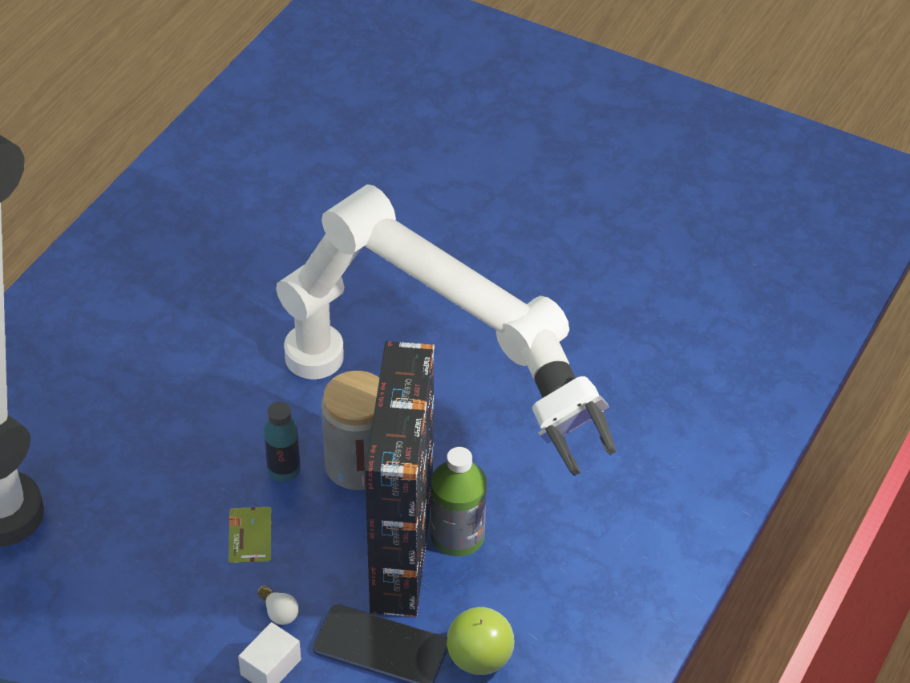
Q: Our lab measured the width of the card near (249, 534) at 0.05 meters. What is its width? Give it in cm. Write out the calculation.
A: True span = 5.0 cm (from the question)
So the width is 5.0 cm.
